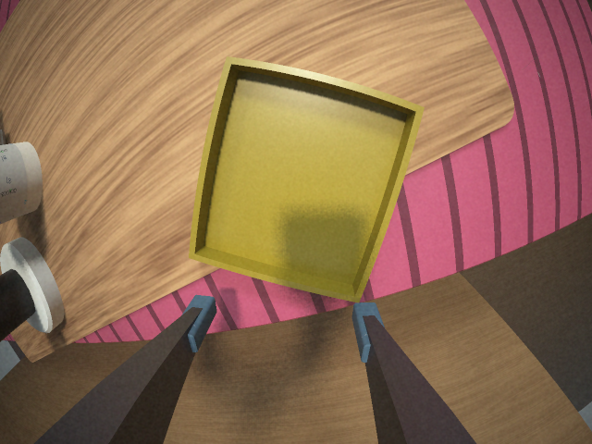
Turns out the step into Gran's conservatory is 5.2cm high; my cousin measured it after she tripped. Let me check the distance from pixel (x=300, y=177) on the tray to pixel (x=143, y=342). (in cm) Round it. 89cm
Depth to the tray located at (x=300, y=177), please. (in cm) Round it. 12cm
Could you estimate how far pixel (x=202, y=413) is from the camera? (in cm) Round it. 41cm
